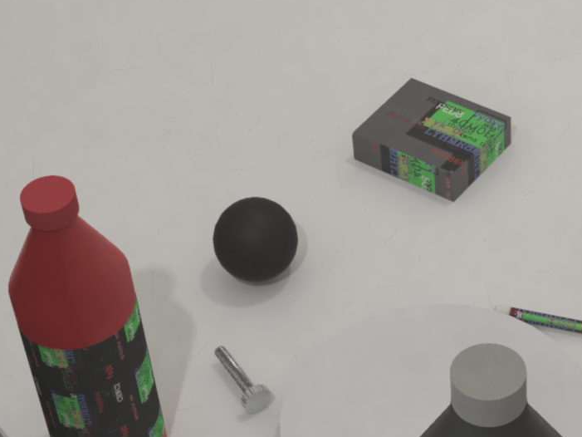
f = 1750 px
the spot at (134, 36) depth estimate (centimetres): 139.1
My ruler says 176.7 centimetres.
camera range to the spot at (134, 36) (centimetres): 176.7
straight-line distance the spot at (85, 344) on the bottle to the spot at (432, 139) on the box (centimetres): 45.3
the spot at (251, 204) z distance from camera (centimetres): 145.9
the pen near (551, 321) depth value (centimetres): 141.6
